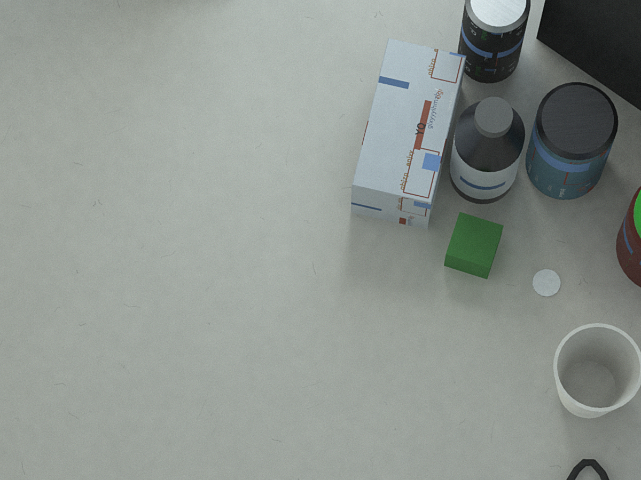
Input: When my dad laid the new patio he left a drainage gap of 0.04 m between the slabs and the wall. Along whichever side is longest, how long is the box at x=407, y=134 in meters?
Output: 0.15 m.
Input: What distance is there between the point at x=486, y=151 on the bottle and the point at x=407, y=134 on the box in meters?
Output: 0.08 m.
